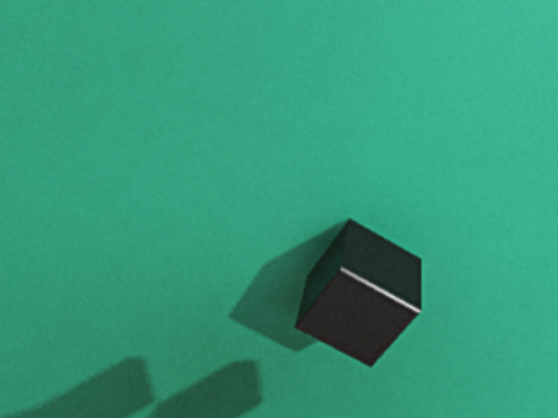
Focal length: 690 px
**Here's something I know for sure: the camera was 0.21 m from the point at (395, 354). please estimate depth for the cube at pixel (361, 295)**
Depth: 0.171 m.

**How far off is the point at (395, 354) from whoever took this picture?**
0.21 m, going by the figure you gave.

